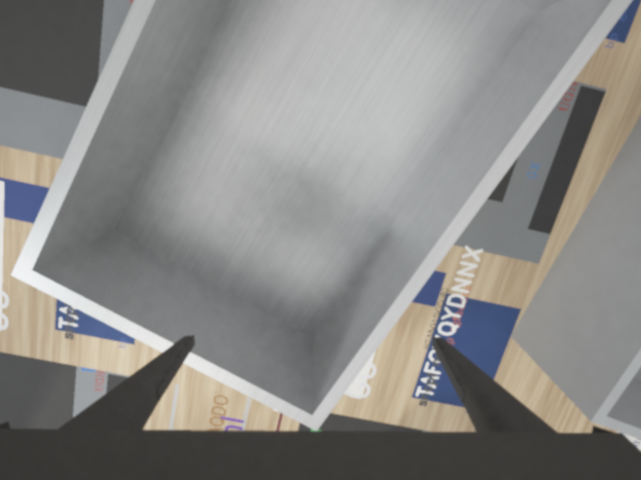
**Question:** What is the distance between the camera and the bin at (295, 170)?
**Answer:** 253 mm

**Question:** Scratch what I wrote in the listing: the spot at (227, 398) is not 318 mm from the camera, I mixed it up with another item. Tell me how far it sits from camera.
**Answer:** 300 mm

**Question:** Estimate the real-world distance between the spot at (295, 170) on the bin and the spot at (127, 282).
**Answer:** 117 mm

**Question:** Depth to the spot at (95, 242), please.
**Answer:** 237 mm

